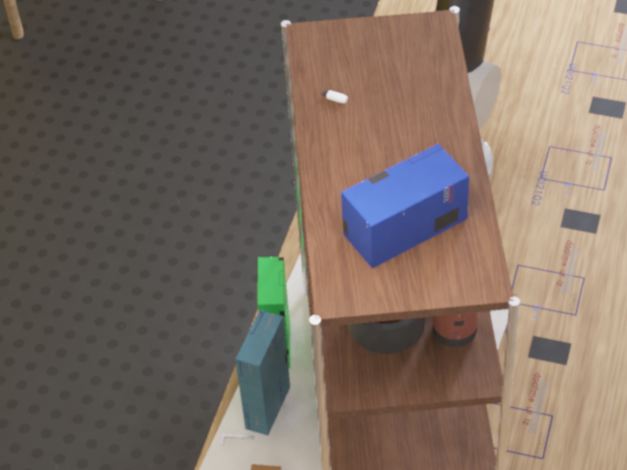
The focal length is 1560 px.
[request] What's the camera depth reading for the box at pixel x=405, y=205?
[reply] 5.5 feet
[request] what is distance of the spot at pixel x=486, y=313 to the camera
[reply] 6.2 feet
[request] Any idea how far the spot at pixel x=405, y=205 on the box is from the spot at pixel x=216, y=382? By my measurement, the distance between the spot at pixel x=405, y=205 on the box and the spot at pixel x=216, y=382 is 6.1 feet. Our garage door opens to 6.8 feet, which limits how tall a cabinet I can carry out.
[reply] 6.1 feet
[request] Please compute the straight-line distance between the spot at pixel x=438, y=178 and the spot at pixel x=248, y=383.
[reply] 2 feet
